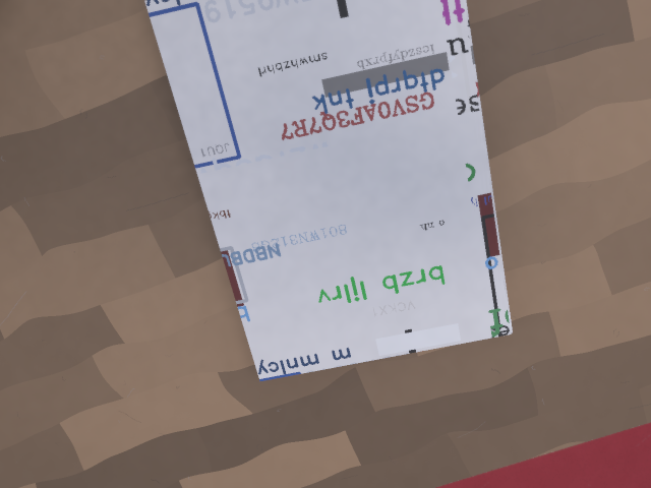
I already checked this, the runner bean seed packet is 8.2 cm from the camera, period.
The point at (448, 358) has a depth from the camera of 33.8 cm.
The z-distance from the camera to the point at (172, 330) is 33.4 cm.
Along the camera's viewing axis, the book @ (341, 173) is 29.3 cm out.
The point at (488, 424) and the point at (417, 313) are 7.9 cm apart.
